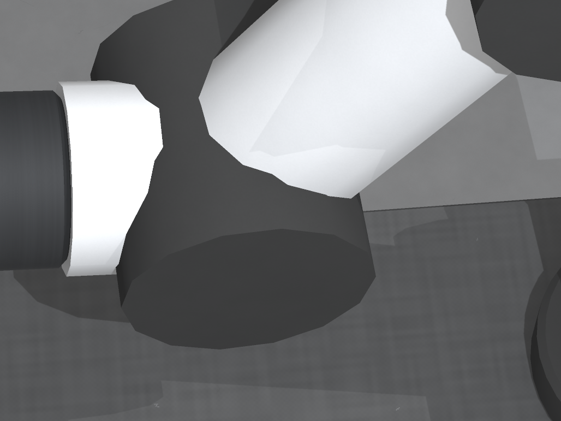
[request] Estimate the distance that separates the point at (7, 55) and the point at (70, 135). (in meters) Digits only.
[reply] 1.353
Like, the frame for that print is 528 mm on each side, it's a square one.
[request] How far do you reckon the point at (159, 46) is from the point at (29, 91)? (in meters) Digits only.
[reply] 0.056
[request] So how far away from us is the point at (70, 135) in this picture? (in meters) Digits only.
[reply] 0.842
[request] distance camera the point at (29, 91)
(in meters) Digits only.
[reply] 0.868
